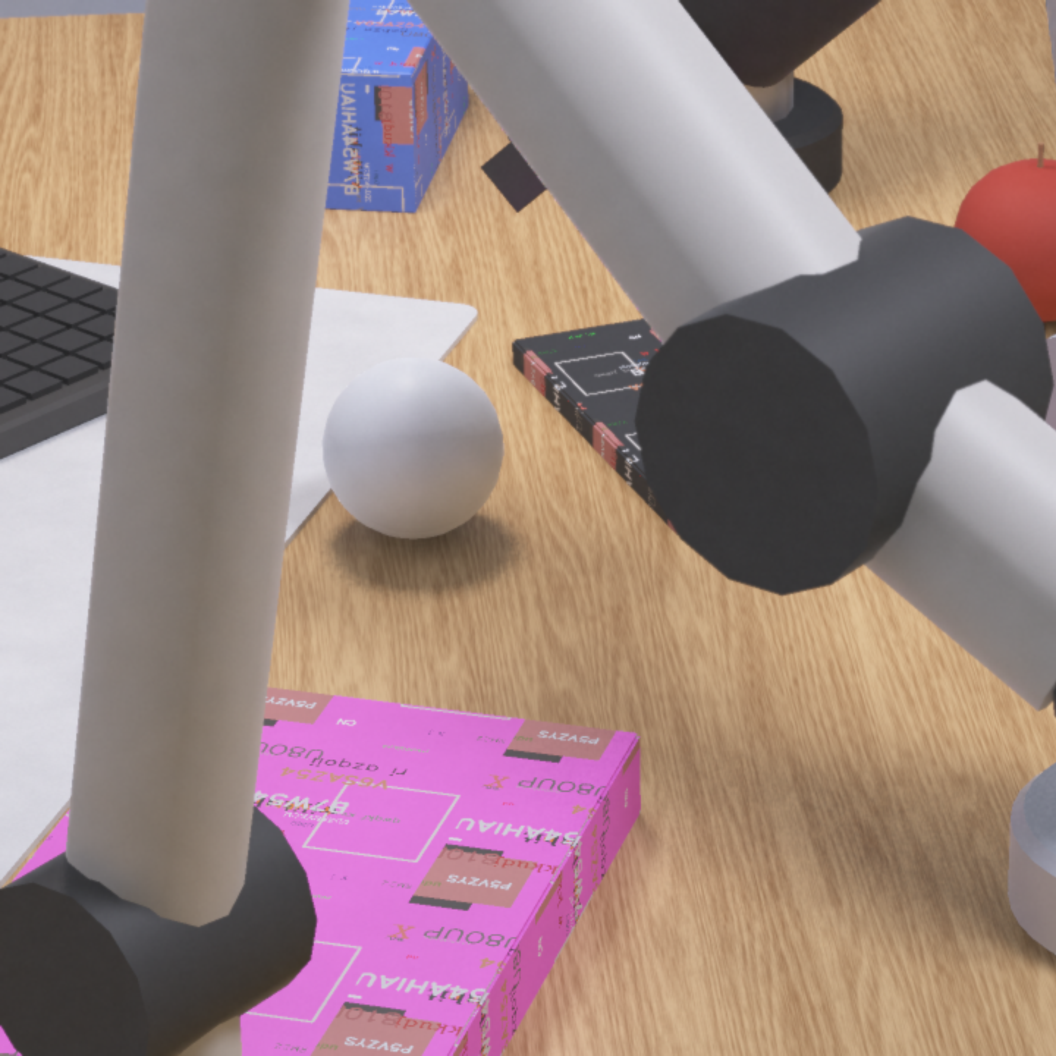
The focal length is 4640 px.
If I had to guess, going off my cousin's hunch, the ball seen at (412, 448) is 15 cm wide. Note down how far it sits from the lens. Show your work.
Physical size: about 6.5 cm
Opposite edges: (323, 448), (502, 448)
Size in the image = 502 - 323 = 179 px
Distance = focal length * physical size / size in the image = 4640 * 6.5 / 179 = 168.5 cm
